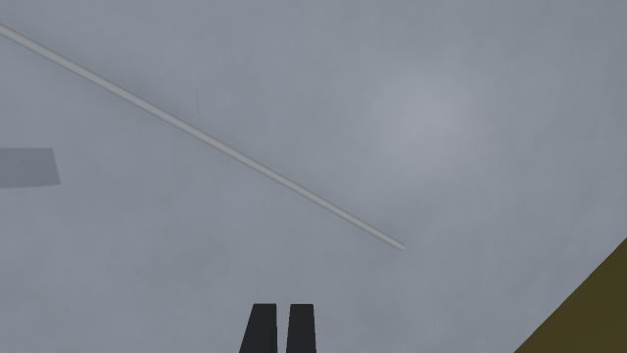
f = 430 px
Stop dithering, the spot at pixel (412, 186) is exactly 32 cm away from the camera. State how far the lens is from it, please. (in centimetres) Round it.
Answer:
32 cm.
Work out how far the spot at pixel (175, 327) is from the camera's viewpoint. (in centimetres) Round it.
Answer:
Approx. 30 cm.
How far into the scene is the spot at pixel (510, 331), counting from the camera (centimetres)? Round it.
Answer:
Approx. 38 cm.
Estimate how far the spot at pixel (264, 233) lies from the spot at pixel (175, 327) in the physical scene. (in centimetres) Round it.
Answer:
Approx. 9 cm.
